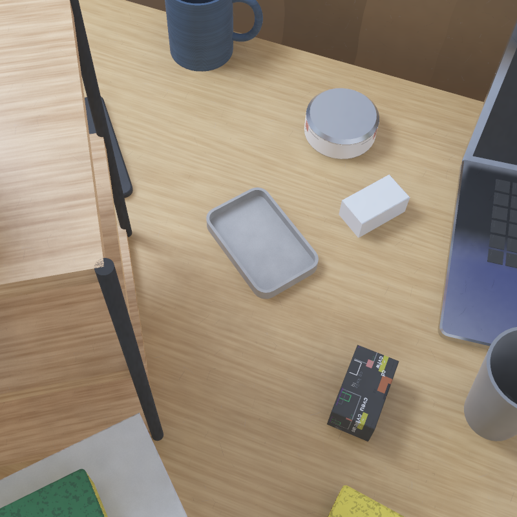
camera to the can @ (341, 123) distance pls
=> 83.6 centimetres
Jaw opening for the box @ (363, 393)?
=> 4.1 centimetres
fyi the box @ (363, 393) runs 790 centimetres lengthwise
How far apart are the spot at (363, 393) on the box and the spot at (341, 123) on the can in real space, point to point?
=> 32.3 centimetres
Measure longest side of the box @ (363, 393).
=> 790 centimetres can't be right. It looks like about 7.9 centimetres.
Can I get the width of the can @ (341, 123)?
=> 8.3 centimetres
